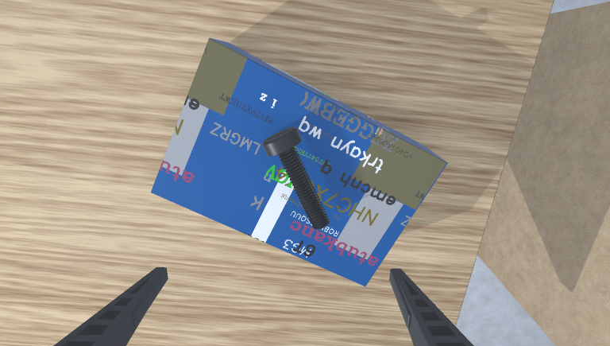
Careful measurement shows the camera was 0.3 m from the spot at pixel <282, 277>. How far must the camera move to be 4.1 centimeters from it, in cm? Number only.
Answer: 25.9
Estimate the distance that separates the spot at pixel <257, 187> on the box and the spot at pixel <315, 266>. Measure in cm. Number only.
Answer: 11.4
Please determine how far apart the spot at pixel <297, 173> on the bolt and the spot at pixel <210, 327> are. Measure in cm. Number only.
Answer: 20.8
